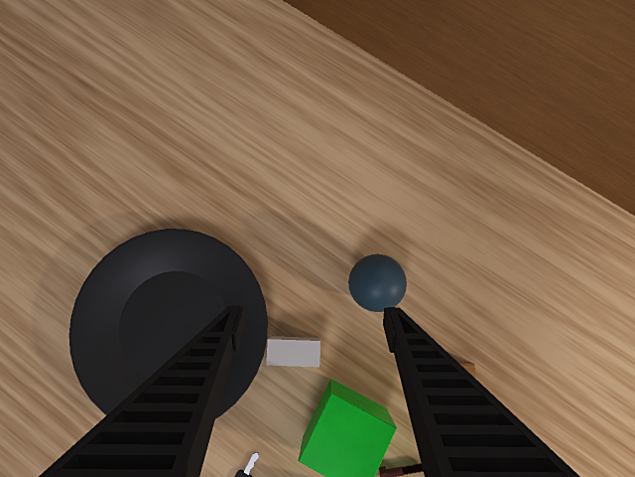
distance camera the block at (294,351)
384 mm.
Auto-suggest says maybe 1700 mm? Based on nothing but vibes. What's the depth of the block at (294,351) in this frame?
384 mm.
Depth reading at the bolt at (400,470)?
384 mm.
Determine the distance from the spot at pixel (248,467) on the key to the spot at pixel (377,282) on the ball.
228 mm.
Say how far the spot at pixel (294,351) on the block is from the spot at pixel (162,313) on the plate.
150 mm.
